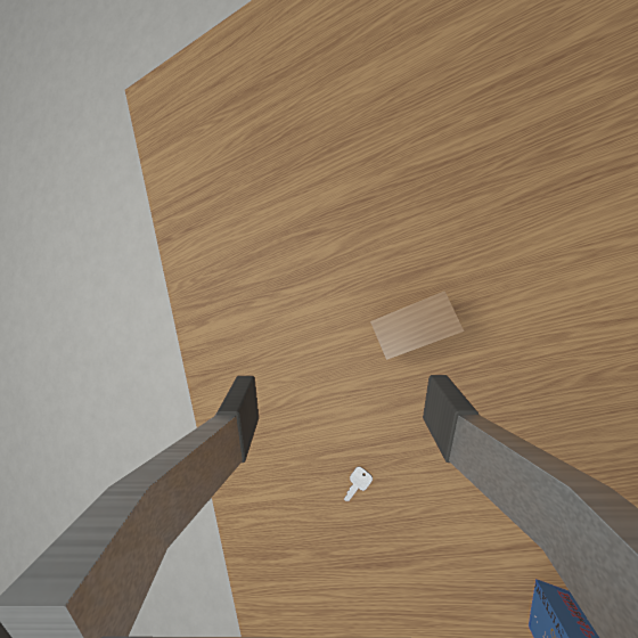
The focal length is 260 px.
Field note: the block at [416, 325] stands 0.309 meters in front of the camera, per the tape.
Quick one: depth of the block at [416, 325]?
0.309 meters.
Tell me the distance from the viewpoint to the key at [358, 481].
0.367 meters.
